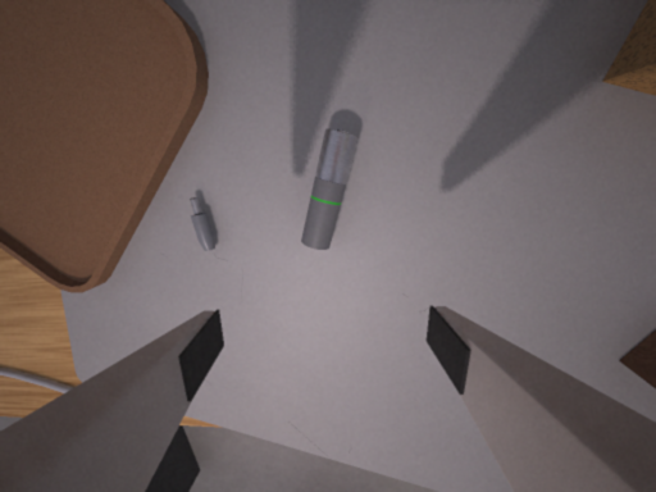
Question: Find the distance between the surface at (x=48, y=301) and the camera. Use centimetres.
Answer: approximately 21.3 cm

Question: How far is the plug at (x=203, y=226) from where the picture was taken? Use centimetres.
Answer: approximately 16 cm

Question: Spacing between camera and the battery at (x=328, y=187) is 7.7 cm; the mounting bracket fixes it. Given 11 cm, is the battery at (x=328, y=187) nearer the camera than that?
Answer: yes

